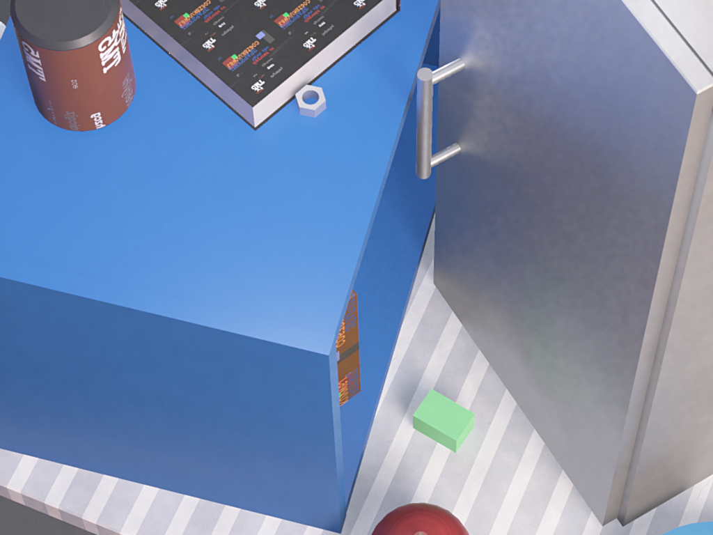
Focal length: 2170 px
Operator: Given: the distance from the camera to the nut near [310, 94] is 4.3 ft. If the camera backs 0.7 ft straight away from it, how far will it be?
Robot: 5 ft
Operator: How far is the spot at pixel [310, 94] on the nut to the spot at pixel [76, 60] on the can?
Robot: roughly 0.5 ft
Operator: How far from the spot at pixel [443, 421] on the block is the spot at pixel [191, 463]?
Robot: roughly 0.6 ft
